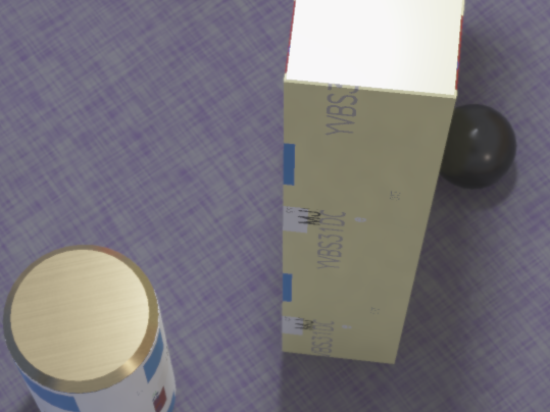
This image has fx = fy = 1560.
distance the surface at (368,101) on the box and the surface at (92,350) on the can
approx 192mm
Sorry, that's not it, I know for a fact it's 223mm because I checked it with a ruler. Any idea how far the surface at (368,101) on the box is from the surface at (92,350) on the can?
I get 223mm.
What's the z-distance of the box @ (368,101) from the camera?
593mm.
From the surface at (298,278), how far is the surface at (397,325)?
Straight line: 76mm.
